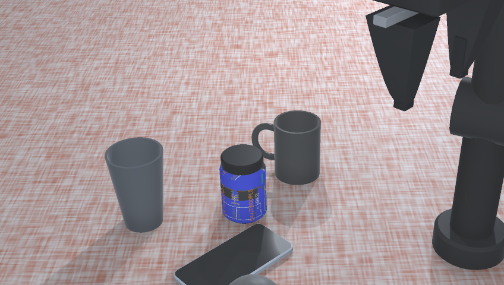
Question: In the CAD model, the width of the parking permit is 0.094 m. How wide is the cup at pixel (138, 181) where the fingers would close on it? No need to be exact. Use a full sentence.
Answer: The physical width of the cup at pixel (138, 181) comes out to 0.06 m.

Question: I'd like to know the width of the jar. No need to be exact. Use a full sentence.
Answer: The jar has a width of 0.06 m.

